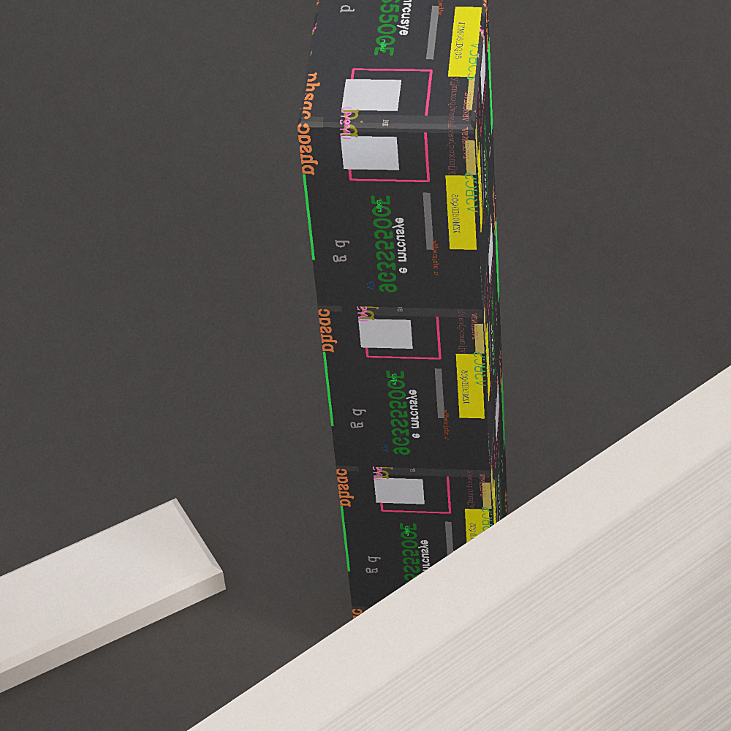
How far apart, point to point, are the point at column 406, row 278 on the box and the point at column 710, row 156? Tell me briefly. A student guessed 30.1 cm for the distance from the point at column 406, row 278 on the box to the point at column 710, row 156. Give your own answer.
Close to 25.7 cm.
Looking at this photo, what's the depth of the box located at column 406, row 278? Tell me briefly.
Roughly 60.1 cm from the viewpoint.
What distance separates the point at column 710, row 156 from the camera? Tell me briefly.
Roughly 83.3 cm.
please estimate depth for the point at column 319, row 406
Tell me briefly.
Close to 77.4 cm.
